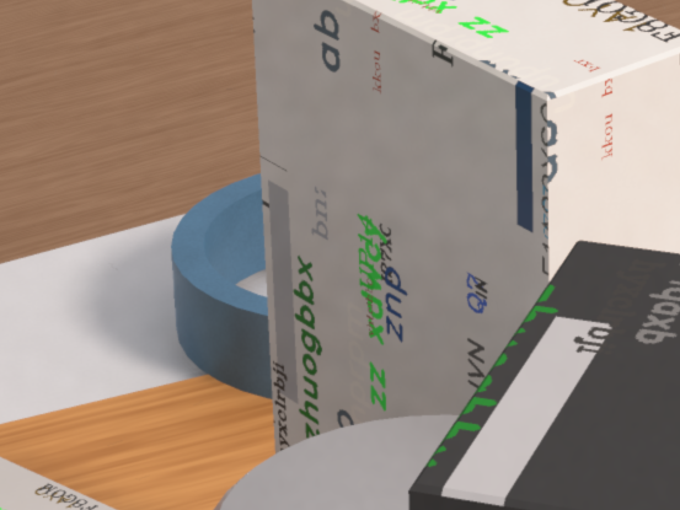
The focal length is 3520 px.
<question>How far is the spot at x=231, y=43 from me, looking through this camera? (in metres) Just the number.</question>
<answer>3.24</answer>
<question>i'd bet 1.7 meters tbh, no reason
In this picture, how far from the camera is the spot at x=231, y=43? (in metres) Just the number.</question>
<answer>3.24</answer>
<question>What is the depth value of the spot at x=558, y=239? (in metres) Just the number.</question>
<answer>0.64</answer>
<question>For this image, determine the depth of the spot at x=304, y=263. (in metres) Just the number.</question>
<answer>0.711</answer>
